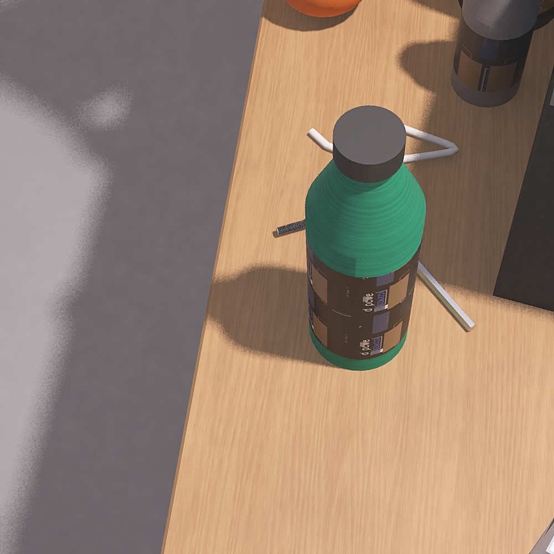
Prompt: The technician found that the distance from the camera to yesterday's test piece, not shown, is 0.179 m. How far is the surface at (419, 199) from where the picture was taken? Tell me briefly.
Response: 0.453 m from the camera.

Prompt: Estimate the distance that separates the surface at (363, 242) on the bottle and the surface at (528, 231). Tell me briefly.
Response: Close to 0.111 m.

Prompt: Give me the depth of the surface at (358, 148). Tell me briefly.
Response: Maybe 0.414 m.

